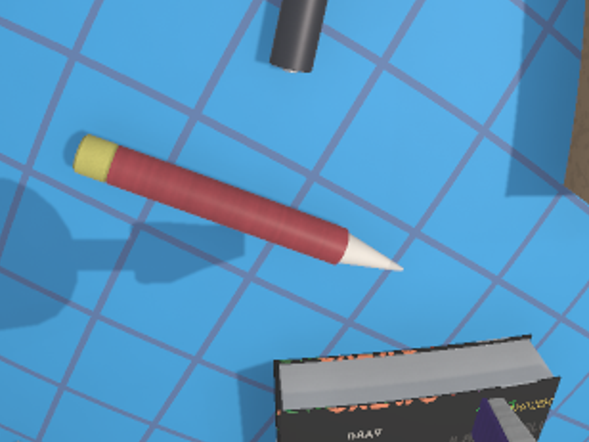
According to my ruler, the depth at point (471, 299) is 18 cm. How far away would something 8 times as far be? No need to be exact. Going by the figure you gave, it's 144 cm.
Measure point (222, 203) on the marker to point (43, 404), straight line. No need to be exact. From point (222, 203) on the marker to point (43, 404) it is 11 cm.
